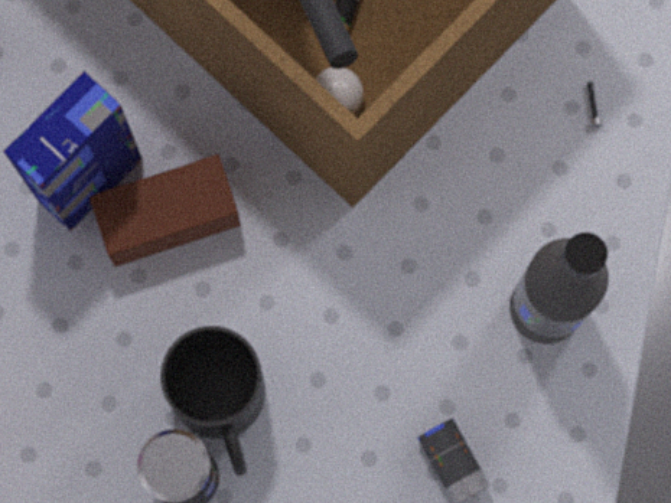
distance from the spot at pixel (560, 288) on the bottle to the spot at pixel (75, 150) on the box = 0.4 m
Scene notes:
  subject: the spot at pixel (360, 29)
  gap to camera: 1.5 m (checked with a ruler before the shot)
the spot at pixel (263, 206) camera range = 1.5 m
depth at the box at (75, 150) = 1.3 m
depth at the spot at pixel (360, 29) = 1.5 m
